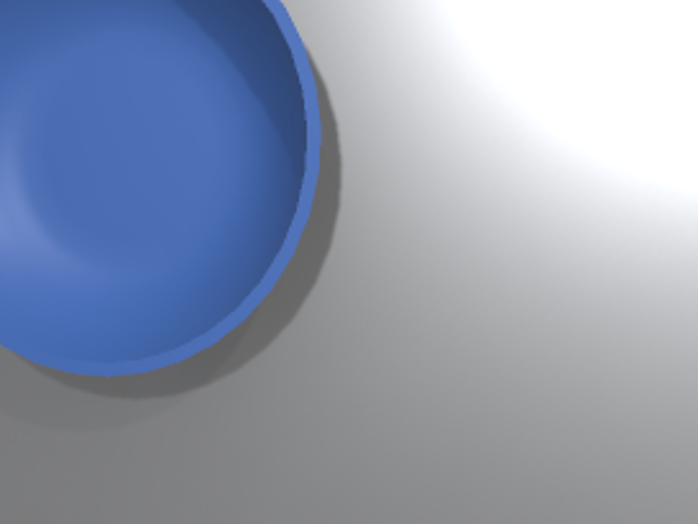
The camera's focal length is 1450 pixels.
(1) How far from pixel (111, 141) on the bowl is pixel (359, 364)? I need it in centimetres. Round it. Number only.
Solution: 8
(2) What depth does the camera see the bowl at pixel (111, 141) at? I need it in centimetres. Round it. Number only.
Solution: 34
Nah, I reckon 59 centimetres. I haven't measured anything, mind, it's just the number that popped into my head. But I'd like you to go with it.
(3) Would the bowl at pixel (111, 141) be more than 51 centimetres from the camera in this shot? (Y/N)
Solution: N
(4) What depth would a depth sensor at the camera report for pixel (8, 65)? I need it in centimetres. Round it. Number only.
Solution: 34
